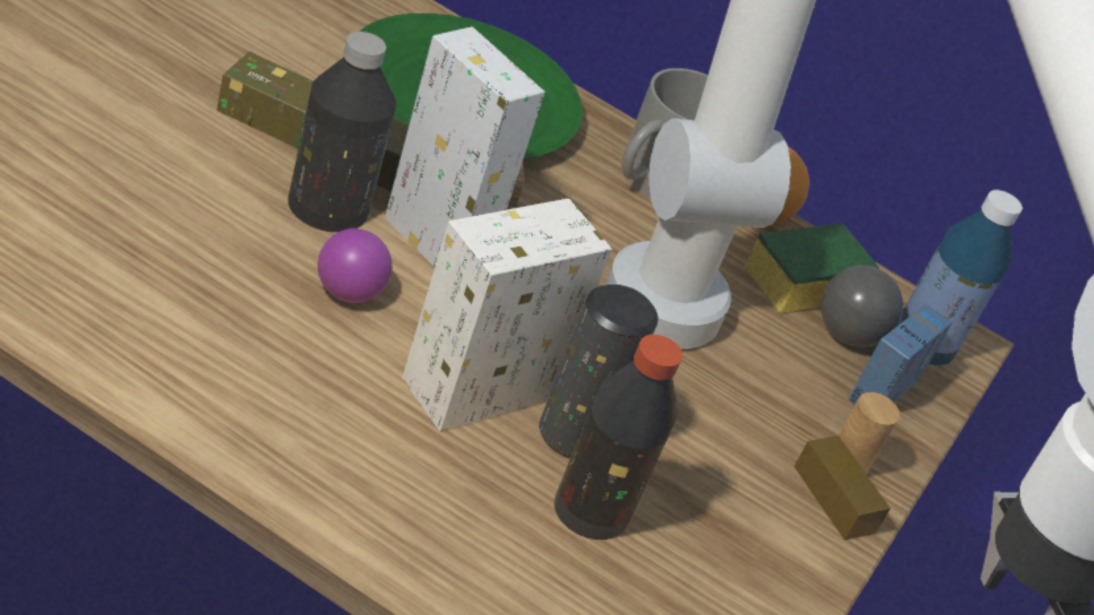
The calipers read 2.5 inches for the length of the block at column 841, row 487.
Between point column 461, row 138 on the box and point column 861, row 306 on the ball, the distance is 10.8 inches.
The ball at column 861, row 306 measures 2 inches across.
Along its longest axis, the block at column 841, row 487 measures 2.5 inches.
